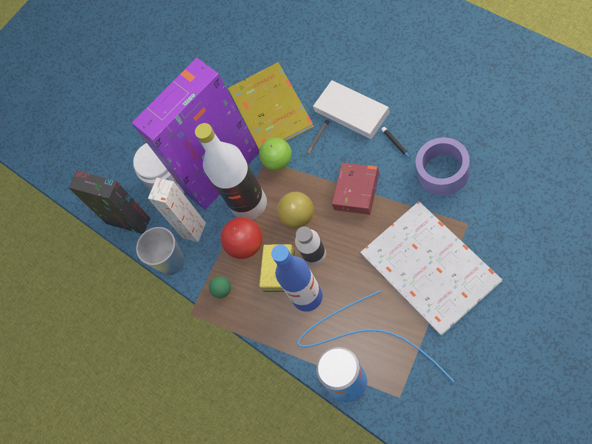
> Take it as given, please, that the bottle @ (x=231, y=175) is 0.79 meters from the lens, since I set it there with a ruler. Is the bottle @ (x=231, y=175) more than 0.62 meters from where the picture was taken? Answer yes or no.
yes
